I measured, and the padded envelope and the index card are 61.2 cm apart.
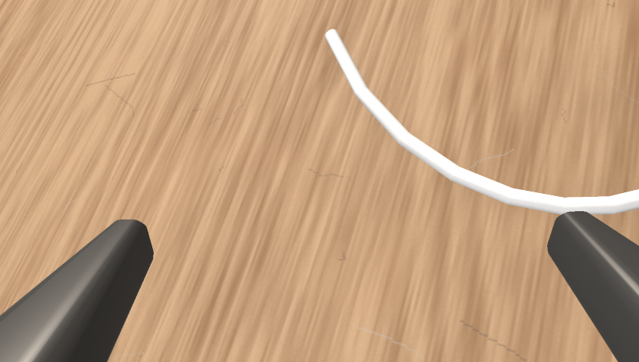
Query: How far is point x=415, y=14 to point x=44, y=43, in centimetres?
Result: 15.1
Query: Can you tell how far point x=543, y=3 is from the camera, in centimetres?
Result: 13.9
